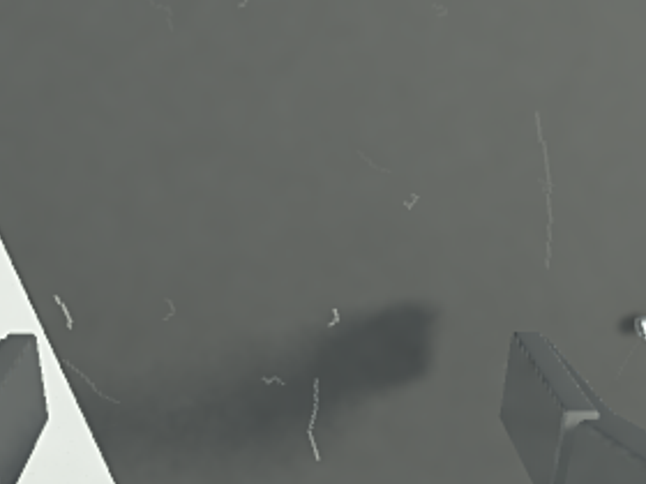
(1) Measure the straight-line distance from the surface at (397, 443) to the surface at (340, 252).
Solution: Taking depth into account, the surface at (397, 443) and the surface at (340, 252) are 2.4 in apart.
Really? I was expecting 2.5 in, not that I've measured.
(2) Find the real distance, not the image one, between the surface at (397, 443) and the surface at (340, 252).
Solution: As the crow flies, the surface at (397, 443) to the surface at (340, 252) is 2.4 in.
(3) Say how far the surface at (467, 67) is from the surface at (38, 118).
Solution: The vector from the surface at (467, 67) to the surface at (38, 118) has a length of 3.8 in.
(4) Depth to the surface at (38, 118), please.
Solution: In camera coordinates, the surface at (38, 118) has a depth of 5.3 in.
